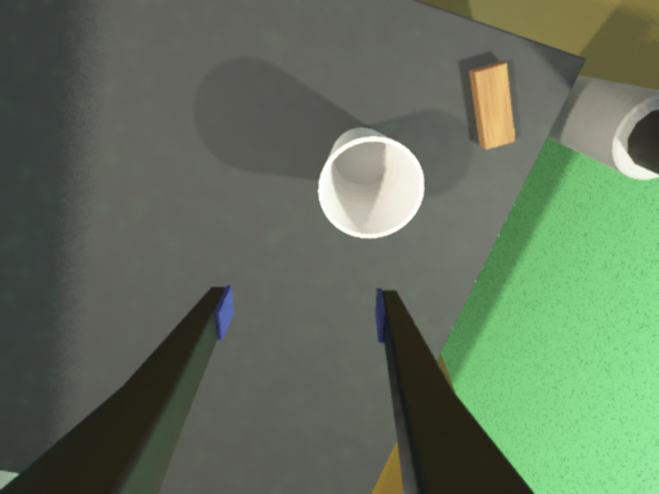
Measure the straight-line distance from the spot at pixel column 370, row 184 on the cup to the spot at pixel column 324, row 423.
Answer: ~368 mm
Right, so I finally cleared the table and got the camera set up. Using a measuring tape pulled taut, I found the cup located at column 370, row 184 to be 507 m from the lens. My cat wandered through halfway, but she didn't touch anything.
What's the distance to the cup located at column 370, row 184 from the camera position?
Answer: That 507 m doesn't fit this picture. I'd estimate 507 mm.
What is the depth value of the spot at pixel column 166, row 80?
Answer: 464 mm or so.
